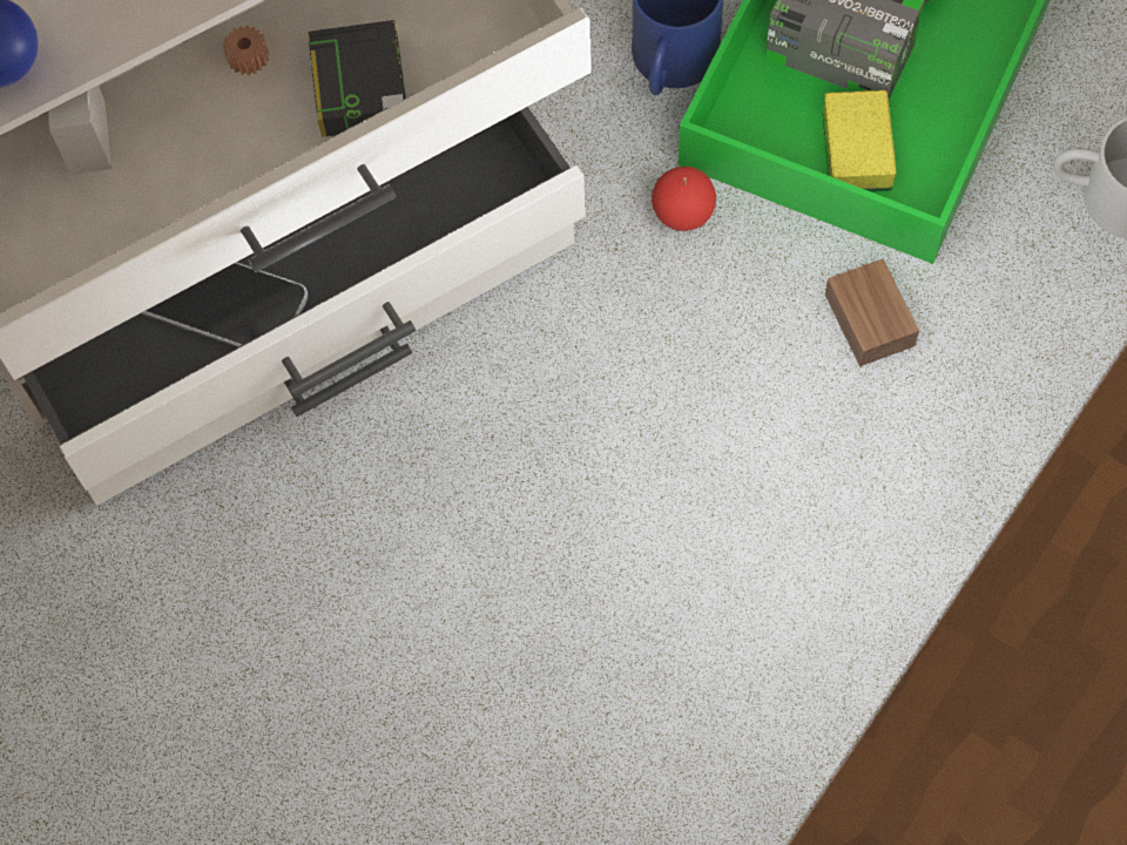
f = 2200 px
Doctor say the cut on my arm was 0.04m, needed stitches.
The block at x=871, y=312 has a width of 0.06m.
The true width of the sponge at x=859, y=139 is 0.06m.
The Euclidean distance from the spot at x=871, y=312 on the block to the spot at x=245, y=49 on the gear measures 0.63m.
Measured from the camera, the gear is 1.71m away.
